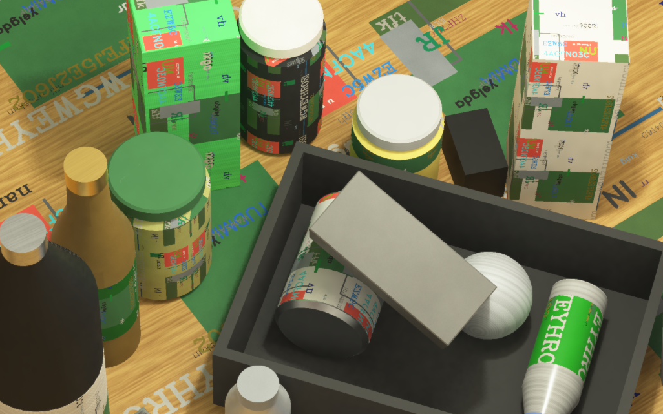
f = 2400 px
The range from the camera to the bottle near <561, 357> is 1.79 meters.
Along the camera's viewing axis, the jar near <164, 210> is 1.76 meters out.
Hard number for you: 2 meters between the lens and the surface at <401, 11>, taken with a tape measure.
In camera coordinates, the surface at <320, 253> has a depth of 1.78 meters.
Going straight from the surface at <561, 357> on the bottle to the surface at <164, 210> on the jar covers 0.31 meters.
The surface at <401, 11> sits 2 meters from the camera.
